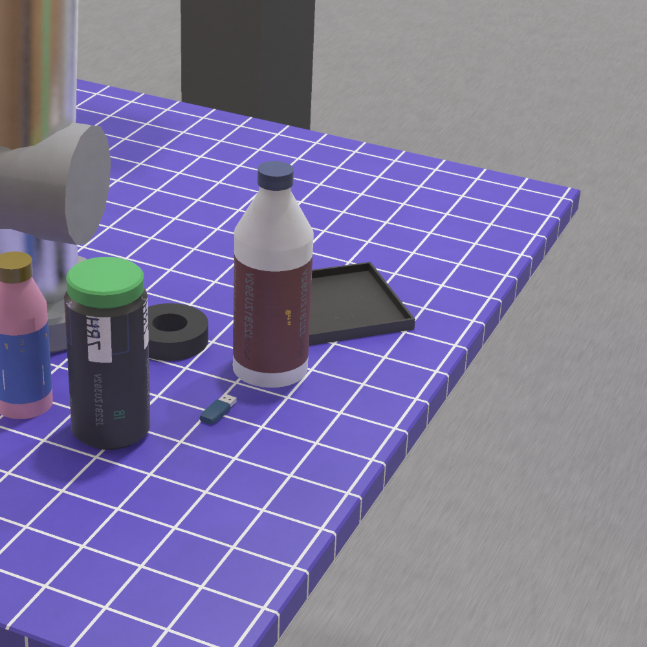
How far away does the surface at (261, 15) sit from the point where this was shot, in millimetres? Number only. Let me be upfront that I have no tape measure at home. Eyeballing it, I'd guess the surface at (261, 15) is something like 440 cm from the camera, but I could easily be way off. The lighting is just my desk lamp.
3161
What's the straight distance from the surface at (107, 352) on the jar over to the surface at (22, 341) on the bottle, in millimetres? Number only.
90
